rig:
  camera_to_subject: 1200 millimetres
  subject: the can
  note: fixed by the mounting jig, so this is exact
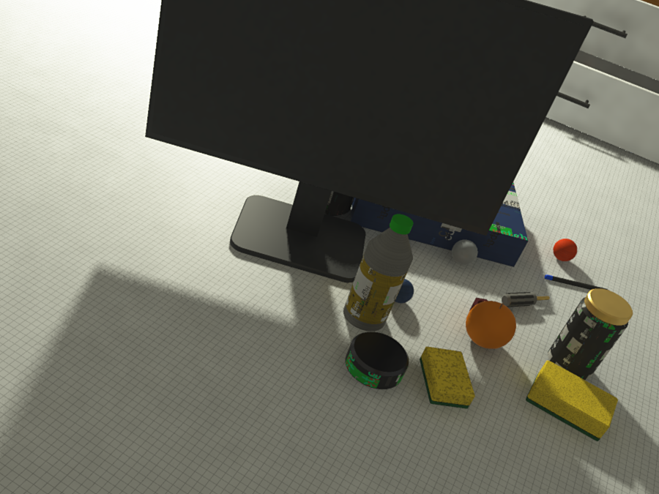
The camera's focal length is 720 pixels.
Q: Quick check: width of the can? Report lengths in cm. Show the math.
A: Depth ~ 120.0 cm (given)
Endpoints: (349, 347), (403, 373)
Span in the image = sqrt((403 - 349)**2 + (373 - 347)**2) = 60 px
True span = depth * span in the image / focal length = 120.0 * 60 / 720 = 10.0 cm
